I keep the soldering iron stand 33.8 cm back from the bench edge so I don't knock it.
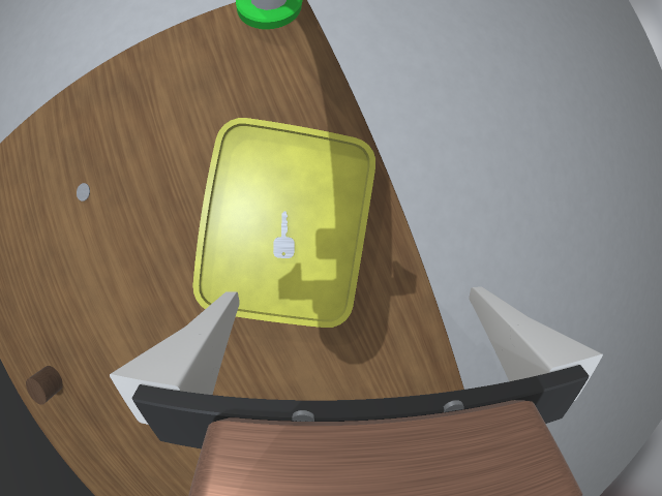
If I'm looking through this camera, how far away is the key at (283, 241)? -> It's 35.6 cm away.
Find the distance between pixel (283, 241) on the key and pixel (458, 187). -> ~106.2 cm
